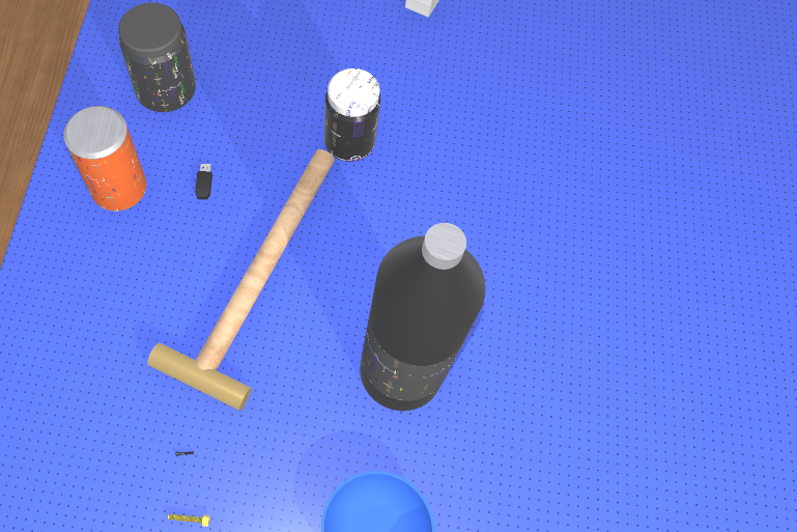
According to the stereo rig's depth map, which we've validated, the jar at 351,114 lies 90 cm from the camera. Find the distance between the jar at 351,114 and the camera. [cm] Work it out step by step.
Distance from the camera ≈ 90.0 cm, as given
So the depth is 90.0 cm.
